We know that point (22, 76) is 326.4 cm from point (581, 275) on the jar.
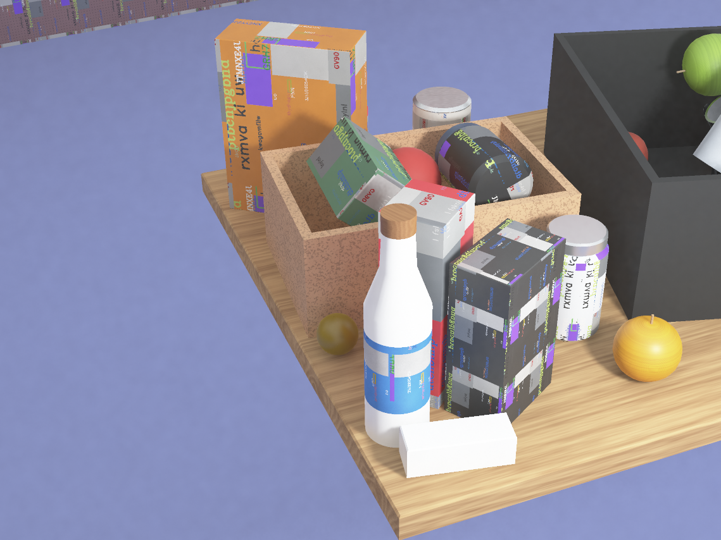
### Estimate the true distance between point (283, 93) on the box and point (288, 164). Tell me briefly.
Point (283, 93) on the box and point (288, 164) are 8.6 cm apart.

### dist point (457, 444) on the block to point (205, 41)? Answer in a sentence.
The 3D distance between point (457, 444) on the block and point (205, 41) comes to 346 cm.

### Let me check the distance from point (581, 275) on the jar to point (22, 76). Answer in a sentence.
Measured in 3D, the distance from point (581, 275) on the jar to point (22, 76) is 326.4 cm.

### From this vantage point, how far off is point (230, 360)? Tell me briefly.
The camera depth at point (230, 360) is 251.1 cm.

